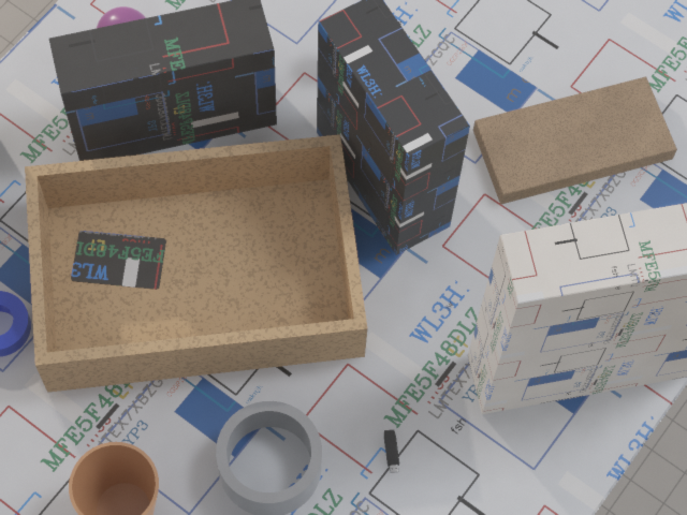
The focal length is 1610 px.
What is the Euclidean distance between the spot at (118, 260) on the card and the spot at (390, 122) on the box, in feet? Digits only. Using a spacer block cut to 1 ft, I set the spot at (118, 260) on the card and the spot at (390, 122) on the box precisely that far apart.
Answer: 1
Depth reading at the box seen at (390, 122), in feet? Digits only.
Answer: 4.2
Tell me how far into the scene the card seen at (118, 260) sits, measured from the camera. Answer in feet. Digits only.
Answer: 4.7
